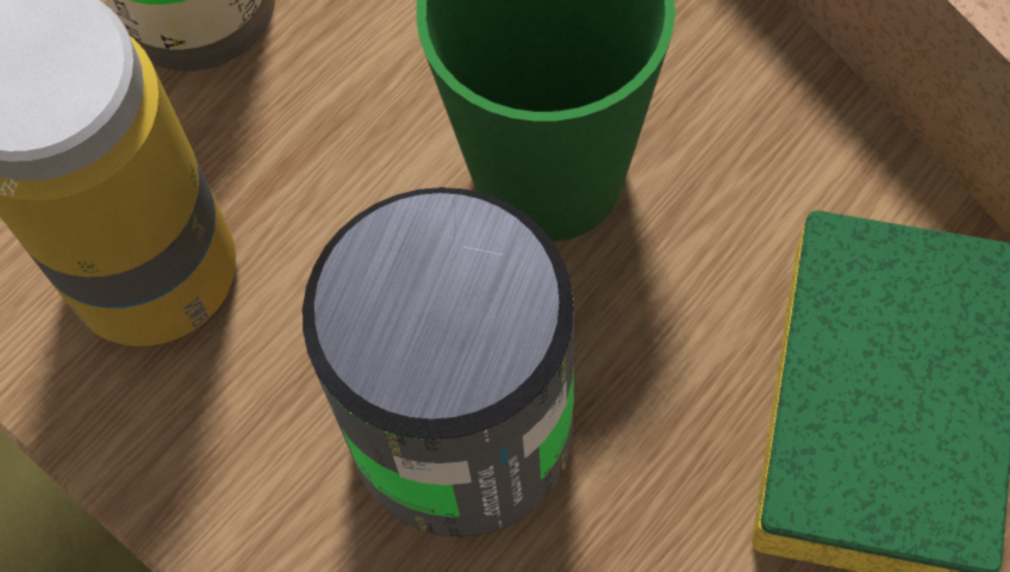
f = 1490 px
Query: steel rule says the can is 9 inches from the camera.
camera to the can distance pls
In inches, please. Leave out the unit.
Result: 9
